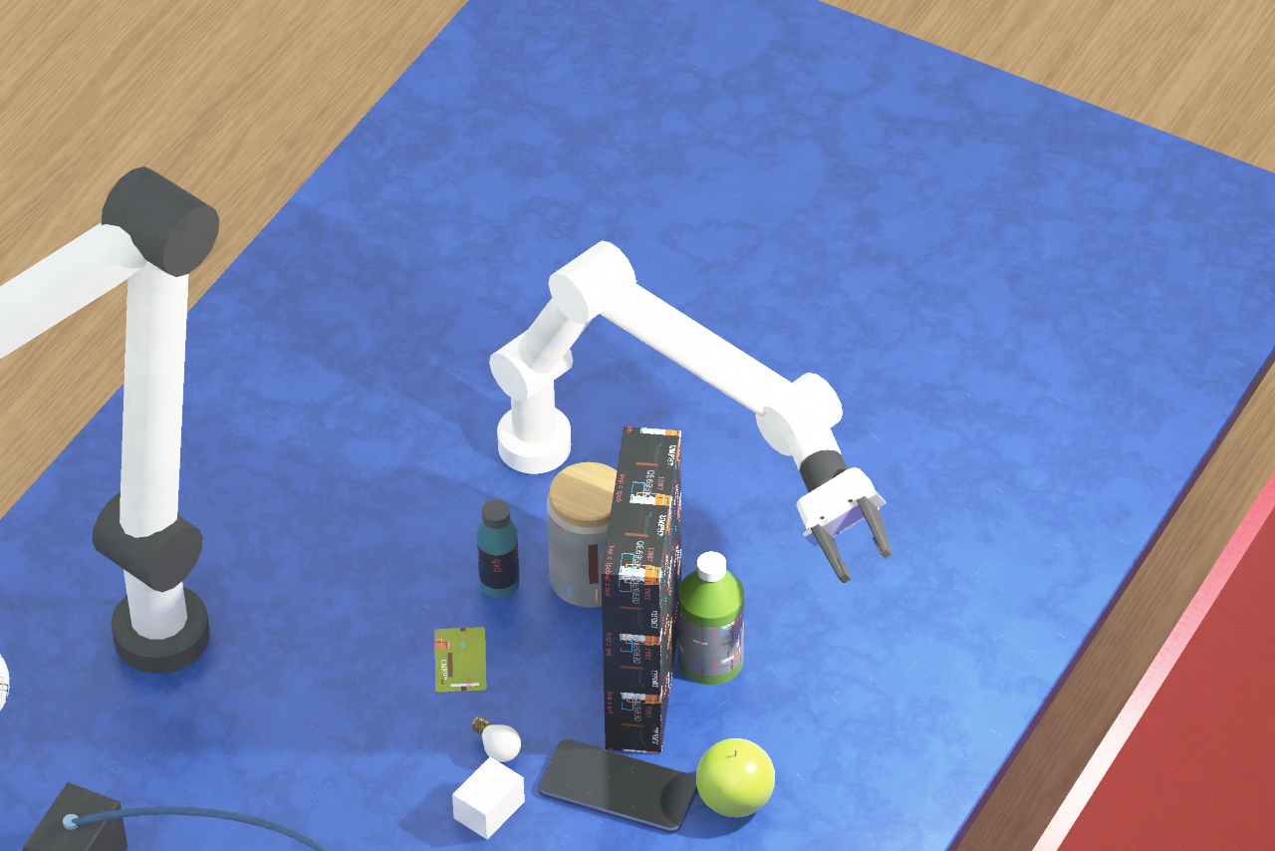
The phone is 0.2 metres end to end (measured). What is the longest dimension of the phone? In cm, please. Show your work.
Real span = 20.0 cm, as given
There's nothing to calculate: the length is 20.0 cm.
